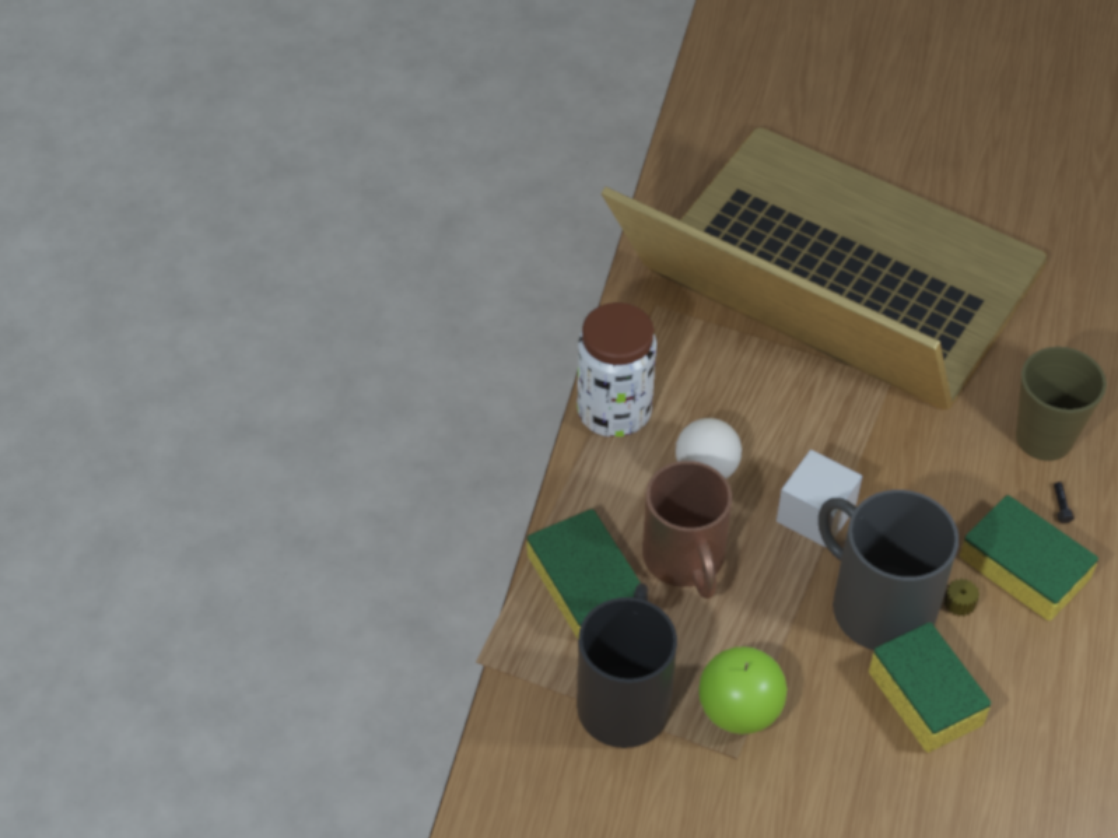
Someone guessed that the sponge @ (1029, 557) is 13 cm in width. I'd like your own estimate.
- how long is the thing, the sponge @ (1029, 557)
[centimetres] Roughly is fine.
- about 10 cm
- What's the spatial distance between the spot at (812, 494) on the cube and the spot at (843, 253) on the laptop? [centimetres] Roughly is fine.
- about 31 cm
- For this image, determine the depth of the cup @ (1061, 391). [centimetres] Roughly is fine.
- about 182 cm
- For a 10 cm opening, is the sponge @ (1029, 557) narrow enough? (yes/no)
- yes
